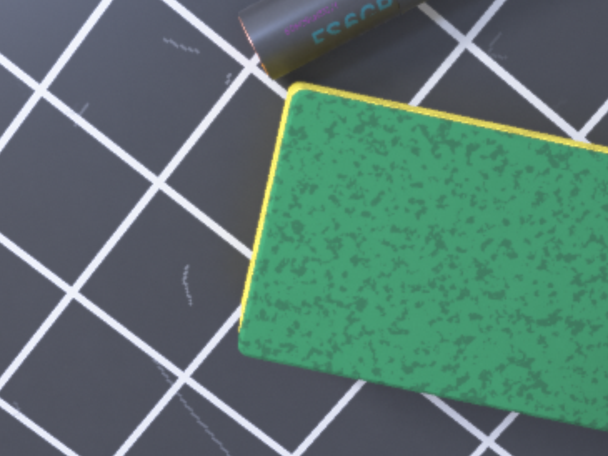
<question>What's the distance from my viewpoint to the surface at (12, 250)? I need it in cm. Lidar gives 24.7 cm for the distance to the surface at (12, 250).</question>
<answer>24.7 cm.</answer>
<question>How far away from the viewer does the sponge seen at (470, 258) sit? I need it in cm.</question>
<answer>~21.5 cm.</answer>
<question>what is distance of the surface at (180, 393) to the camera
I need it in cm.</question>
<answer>~25.7 cm.</answer>
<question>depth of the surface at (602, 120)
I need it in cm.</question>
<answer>~24.6 cm.</answer>
